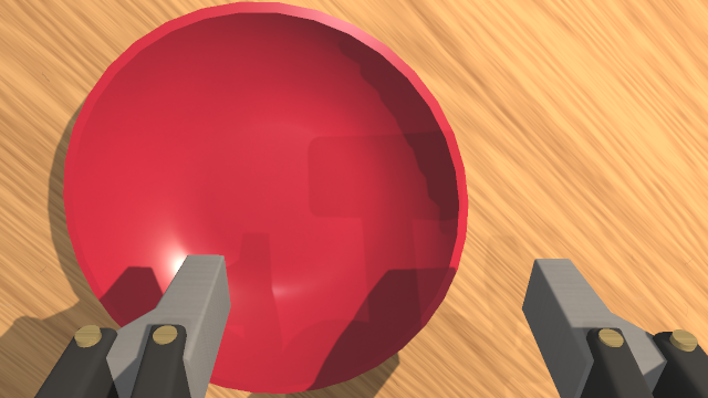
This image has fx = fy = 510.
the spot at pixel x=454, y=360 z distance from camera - 21.2 cm
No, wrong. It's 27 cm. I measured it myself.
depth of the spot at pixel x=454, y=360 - 27 cm
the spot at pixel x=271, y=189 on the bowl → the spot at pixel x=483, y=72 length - 11.4 cm
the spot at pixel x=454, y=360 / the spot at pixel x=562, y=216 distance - 9.4 cm
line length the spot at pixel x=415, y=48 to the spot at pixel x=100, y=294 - 17.8 cm
